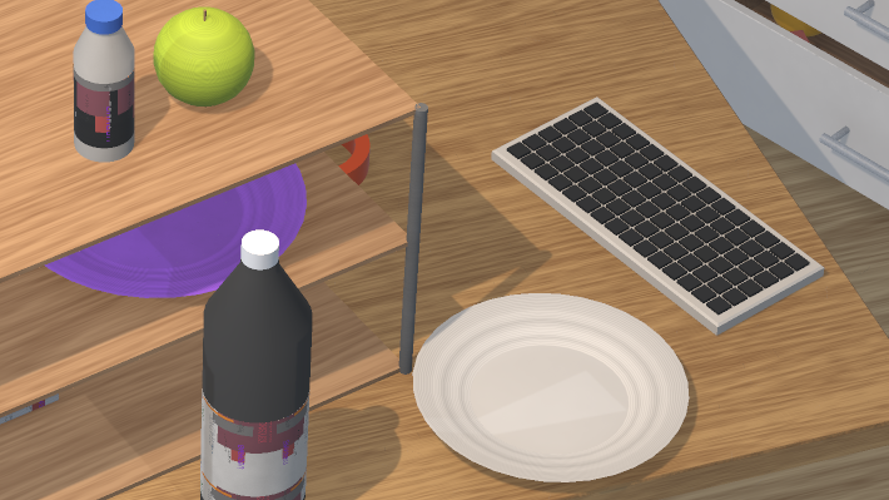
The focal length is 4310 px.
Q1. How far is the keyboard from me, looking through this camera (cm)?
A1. 389 cm

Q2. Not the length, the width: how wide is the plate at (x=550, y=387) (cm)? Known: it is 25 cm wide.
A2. 25 cm

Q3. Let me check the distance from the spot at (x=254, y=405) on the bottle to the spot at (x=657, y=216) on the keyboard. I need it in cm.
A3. 62 cm

